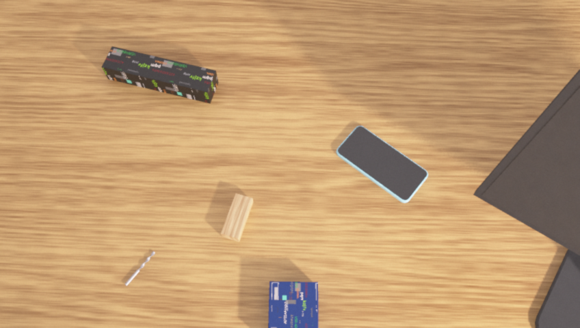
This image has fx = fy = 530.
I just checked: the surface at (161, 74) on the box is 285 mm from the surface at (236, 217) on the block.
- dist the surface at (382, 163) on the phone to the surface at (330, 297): 234 mm.
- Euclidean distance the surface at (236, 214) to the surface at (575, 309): 517 mm.
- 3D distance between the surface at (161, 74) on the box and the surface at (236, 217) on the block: 285 mm.
